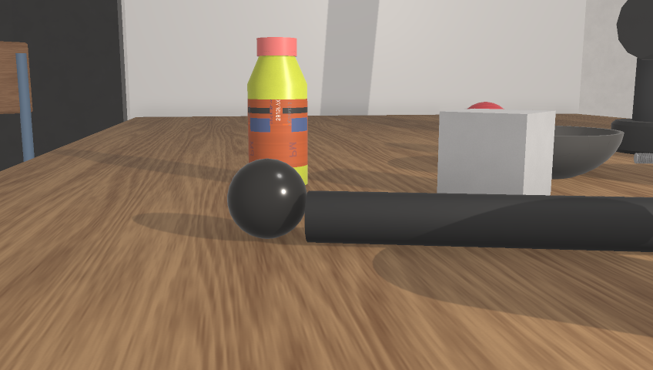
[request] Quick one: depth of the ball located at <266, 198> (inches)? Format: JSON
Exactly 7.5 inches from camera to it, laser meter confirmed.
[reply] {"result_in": 7.5}
